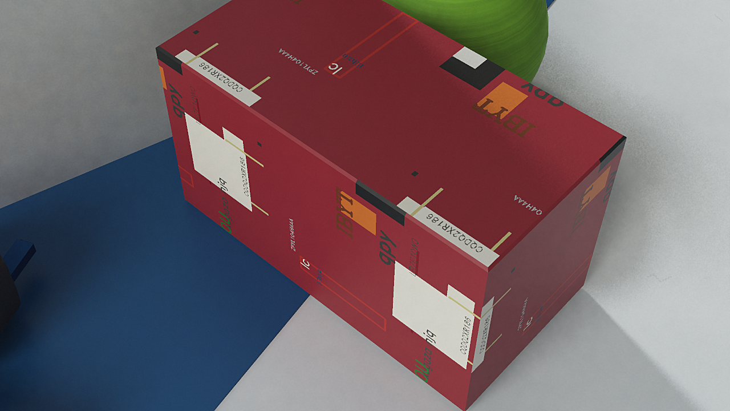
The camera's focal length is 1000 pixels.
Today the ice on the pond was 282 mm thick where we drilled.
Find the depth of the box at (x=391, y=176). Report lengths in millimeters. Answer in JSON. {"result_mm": 272}
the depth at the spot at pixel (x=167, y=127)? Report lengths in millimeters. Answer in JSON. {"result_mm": 378}
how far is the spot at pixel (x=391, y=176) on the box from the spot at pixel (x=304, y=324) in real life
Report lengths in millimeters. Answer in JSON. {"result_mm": 78}
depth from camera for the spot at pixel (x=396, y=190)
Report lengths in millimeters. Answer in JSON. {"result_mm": 269}
